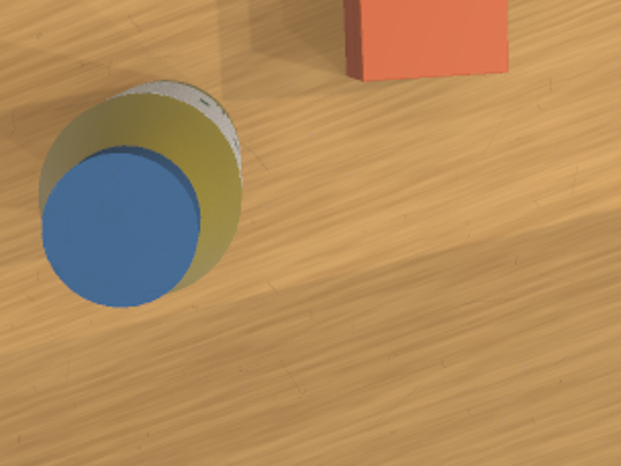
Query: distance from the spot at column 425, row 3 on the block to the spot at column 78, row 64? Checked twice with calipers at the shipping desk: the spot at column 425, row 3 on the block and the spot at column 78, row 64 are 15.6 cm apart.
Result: 15.6 cm.
